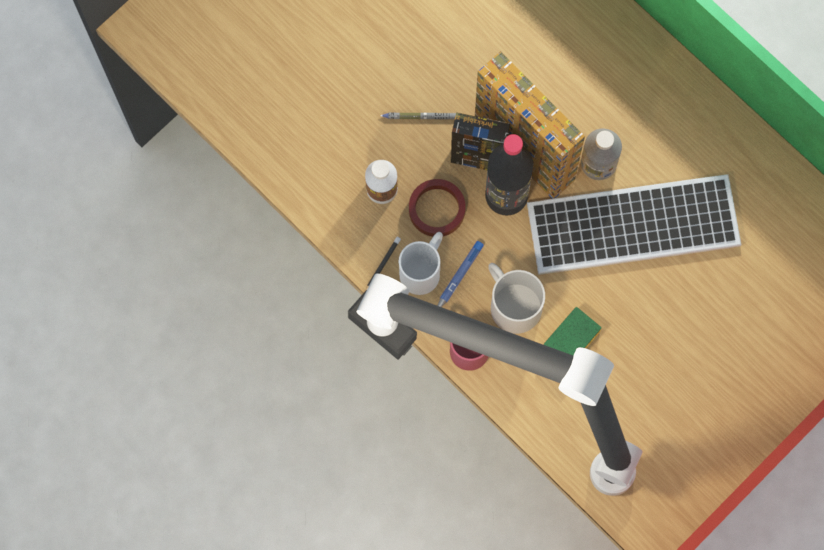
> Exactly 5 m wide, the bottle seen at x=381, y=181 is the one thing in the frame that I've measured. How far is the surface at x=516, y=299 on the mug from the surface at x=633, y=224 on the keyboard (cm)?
Roughly 25 cm.
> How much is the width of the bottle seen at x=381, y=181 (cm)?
Roughly 5 cm. The 5 m figure must have the wrong number or unit.
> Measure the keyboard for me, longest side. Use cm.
That's around 36 cm.
